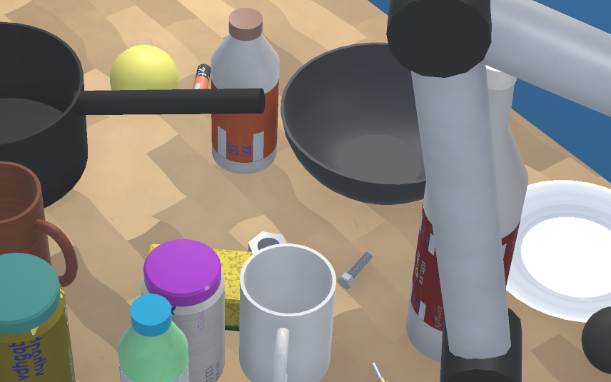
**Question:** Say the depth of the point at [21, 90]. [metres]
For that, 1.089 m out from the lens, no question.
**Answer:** 1.089 m

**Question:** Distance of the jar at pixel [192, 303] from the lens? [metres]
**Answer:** ~0.846 m

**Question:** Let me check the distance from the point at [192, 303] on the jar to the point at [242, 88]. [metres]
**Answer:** ~0.189 m

